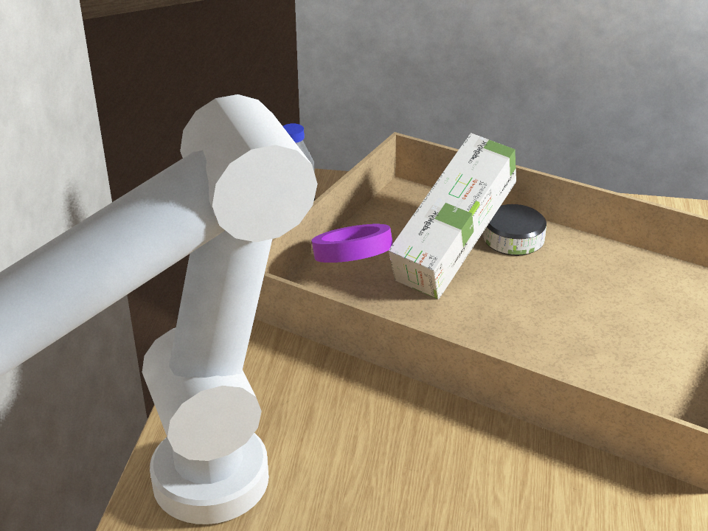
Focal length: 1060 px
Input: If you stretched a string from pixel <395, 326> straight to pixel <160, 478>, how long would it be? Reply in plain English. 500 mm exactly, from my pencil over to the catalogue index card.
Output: About 318 mm.
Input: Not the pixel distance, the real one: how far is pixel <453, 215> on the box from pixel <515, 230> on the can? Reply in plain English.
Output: The distance is about 124 mm.
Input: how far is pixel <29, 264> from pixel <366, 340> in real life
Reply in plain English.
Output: I'd say 499 mm.
